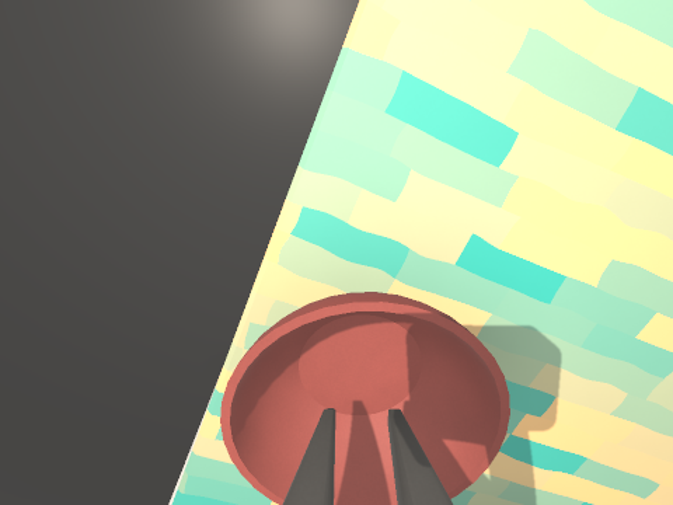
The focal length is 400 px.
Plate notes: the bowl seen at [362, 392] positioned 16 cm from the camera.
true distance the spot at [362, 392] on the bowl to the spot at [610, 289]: 10.1 cm
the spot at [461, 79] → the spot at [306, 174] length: 5.5 cm
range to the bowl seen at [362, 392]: 16 cm
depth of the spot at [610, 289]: 14.8 cm
